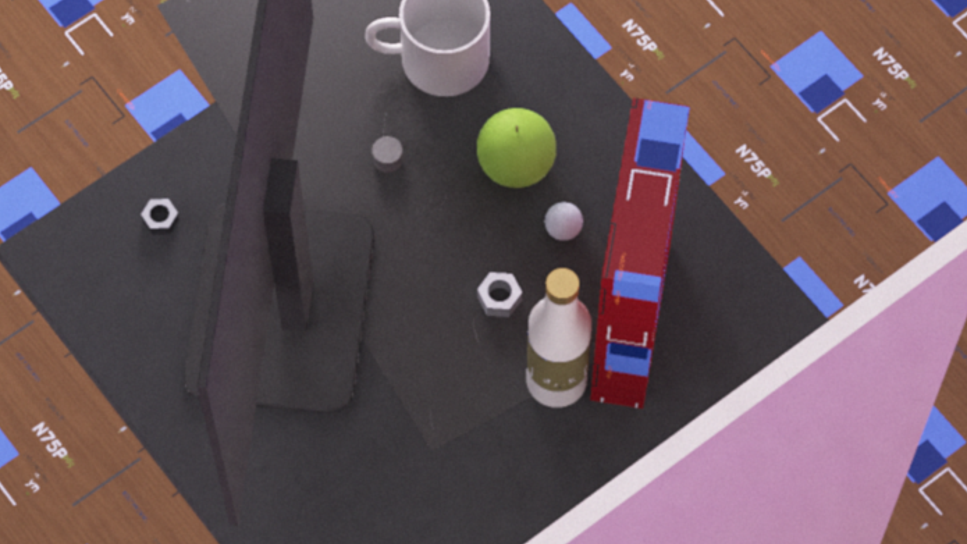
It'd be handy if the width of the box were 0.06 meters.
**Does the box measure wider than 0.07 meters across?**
No.

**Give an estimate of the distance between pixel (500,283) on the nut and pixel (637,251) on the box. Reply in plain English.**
Looks like 0.32 meters.

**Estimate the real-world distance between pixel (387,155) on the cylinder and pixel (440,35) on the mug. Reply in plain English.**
Somewhere around 0.16 meters.

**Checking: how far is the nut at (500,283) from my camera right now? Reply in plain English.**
I'd say 2.9 meters.

